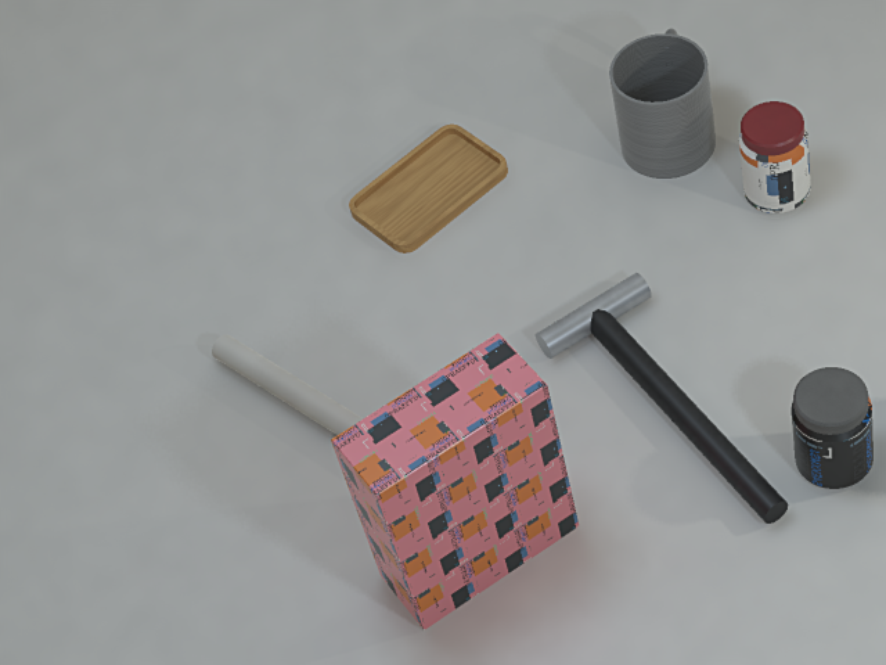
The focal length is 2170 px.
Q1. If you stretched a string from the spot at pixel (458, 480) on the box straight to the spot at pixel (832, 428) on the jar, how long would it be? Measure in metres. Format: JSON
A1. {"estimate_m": 0.31}

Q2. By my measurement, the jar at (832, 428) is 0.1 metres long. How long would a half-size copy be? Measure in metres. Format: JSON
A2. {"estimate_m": 0.05}

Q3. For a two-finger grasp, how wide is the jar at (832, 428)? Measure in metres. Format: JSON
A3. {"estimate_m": 0.06}

